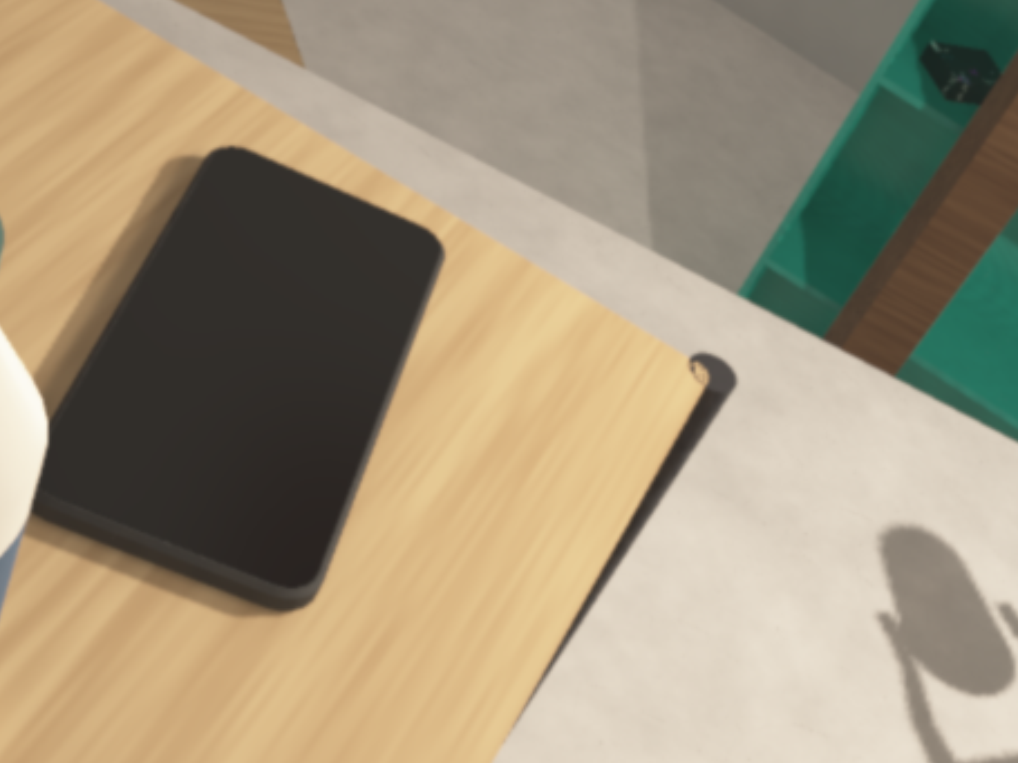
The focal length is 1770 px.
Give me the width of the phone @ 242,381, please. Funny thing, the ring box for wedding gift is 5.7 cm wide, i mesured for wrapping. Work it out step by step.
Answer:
Depth ~ 44.7 cm
Edges: (108, 320), (381, 427)
Span in the image = sqrt((381 - 108)**2 + (427 - 320)**2) = 293 px
Real span = depth * span in the image / focal length = 44.7 * 293 / 1770 = 7.4 cm
